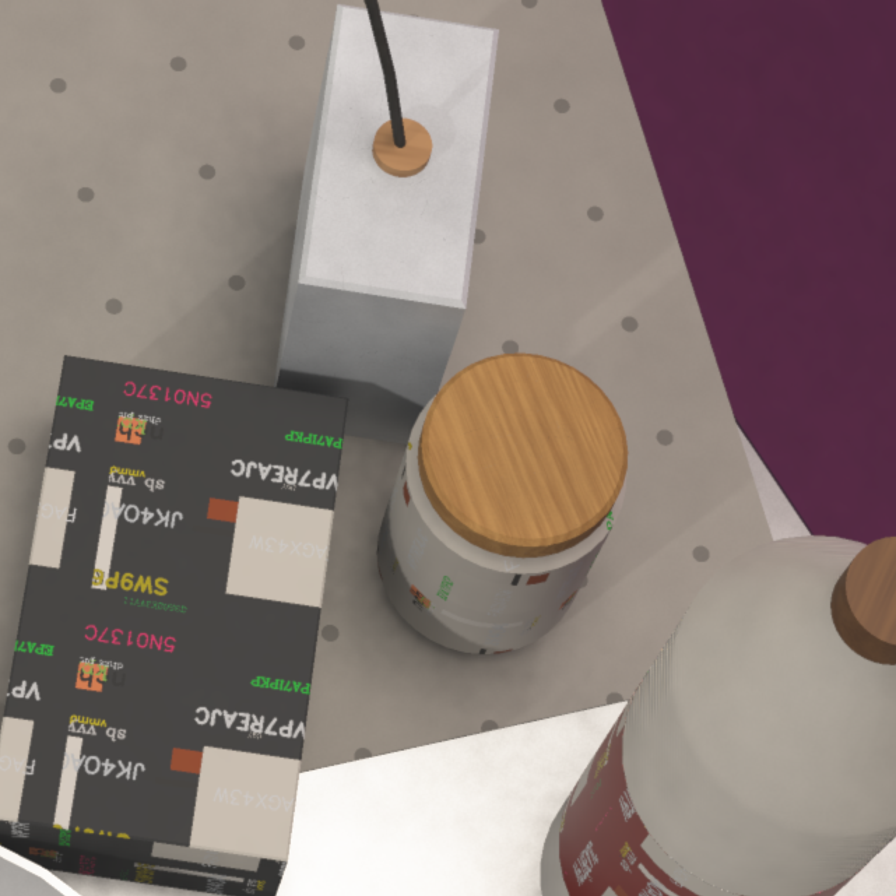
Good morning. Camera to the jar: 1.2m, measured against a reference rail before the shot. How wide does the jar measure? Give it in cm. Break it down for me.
Distance from the camera = 120.0 cm (your figure)
Opposite edges: (404, 454), (598, 551)
Apparent size = √((598 - 404)² + (551 - 454)²) = 217 px
Focal length ≈ 3110 px
Real size = distance from the camera · apparent size / focal length = 120.0 · 217 / 3110 = 8.4 cm
